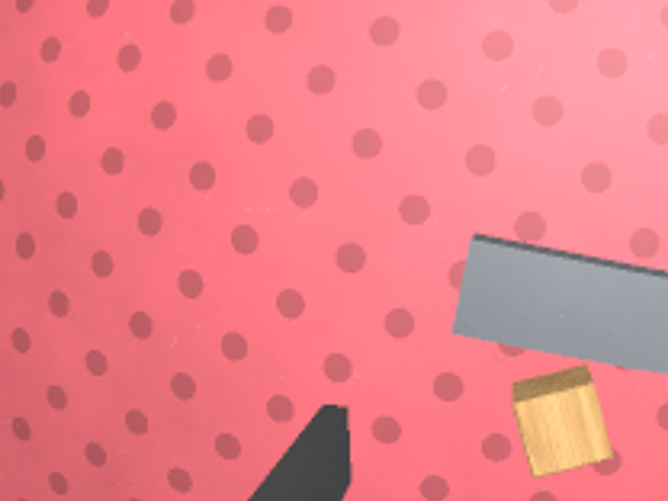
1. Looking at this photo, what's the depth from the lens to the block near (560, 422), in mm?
260 mm
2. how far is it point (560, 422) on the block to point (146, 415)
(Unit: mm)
193 mm
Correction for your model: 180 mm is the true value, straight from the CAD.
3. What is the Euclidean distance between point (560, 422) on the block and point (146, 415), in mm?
180 mm
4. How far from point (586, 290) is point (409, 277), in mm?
73 mm
